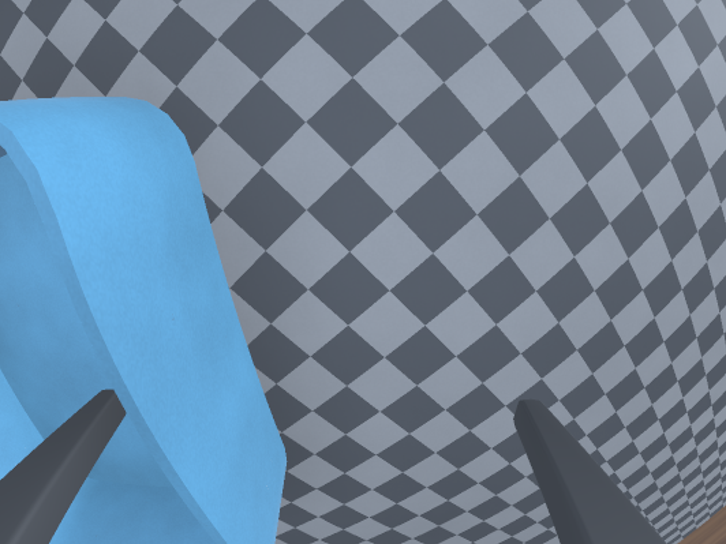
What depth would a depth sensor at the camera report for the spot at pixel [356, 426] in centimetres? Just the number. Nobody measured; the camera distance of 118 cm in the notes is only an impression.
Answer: 13.7
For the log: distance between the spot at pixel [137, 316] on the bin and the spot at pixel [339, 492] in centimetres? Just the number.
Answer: 12.9
